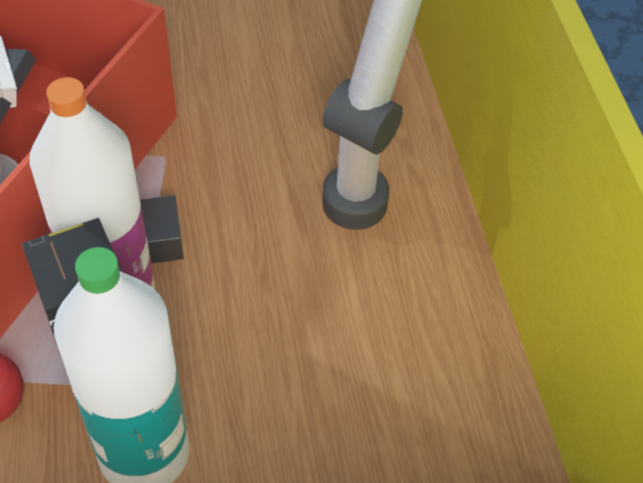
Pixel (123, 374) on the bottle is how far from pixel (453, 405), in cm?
My estimate is 37.8 centimetres.

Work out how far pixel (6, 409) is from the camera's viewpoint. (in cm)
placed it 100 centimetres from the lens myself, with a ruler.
That's 100 centimetres.

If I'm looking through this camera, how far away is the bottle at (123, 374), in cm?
80.9 centimetres from the camera.

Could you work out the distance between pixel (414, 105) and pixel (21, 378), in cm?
59.9 centimetres

